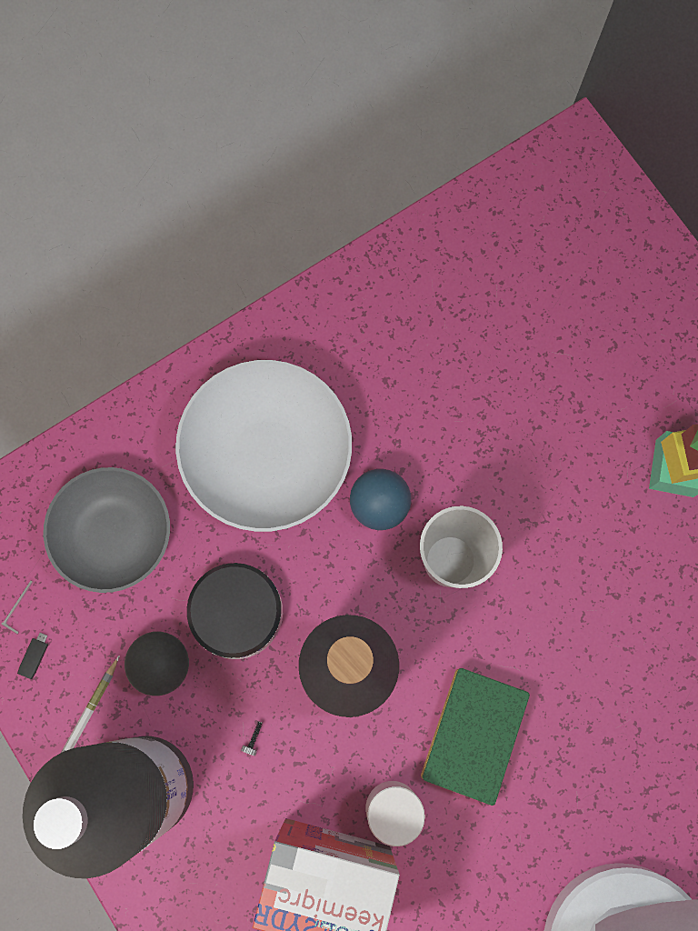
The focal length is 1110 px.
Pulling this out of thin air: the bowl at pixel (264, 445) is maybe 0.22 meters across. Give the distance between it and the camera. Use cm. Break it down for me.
Actual size ≈ 15.9 cm
Endpoints: (176, 445), (351, 445)
Size in pixels = 351 - 176 = 175 px
Depth = focal length × actual size / size in pixels = 1110 × 15.9 / 175 = 100.9 cm
